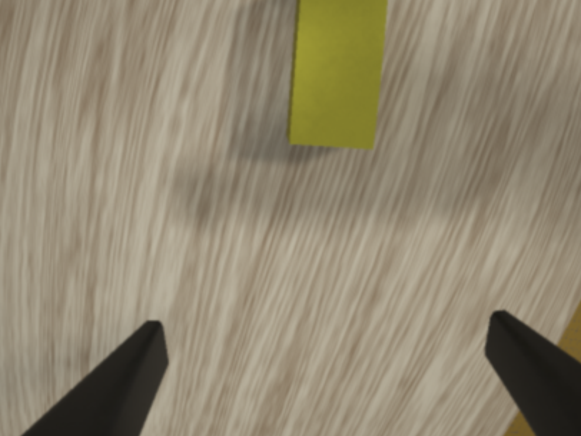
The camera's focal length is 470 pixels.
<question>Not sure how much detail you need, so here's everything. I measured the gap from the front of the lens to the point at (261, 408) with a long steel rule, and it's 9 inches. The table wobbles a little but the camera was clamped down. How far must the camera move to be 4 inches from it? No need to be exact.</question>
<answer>5 inches</answer>
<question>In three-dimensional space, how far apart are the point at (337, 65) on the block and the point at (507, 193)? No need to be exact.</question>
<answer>~4 inches</answer>
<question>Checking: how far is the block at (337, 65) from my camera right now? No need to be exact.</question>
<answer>~6 inches</answer>
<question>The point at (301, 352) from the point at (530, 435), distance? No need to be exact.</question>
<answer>~58 inches</answer>
